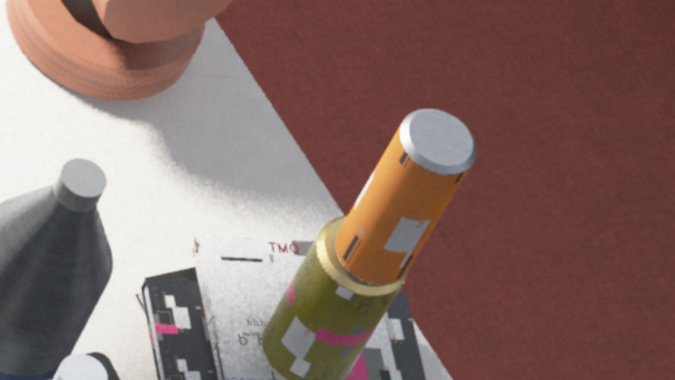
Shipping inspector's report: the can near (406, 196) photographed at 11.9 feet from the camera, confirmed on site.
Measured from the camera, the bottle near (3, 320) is 11.5 feet away.
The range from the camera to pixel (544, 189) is 17.5 feet.
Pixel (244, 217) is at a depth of 13.1 feet.
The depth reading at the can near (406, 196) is 11.9 feet.
